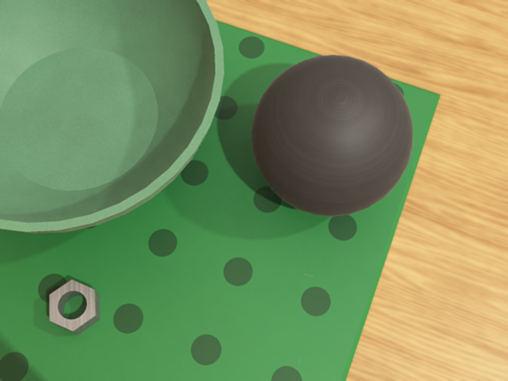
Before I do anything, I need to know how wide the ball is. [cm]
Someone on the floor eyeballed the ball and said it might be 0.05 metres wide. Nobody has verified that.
5.4 centimeters.
